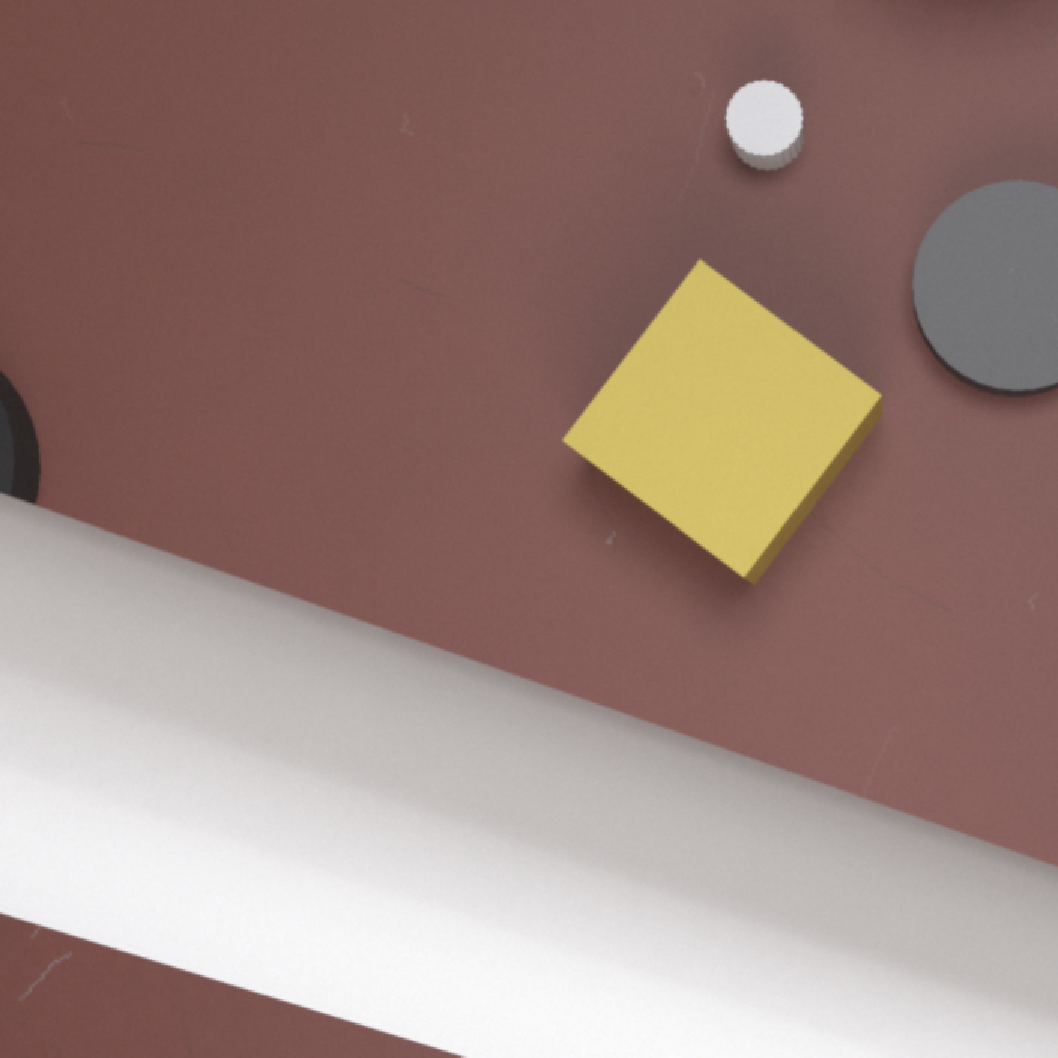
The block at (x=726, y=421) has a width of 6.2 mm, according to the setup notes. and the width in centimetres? I think there's been a mix-up: it looks like 6.2 cm, not 6.2 mm.
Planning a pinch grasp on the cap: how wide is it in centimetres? 2 cm
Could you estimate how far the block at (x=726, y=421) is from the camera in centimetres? 84.9 cm
